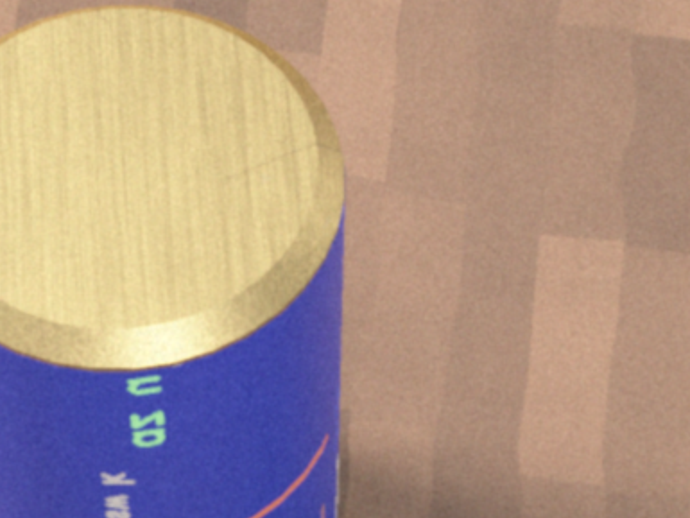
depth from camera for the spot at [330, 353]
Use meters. Approximately 0.432 m
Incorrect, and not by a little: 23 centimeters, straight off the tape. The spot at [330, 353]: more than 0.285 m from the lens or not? No
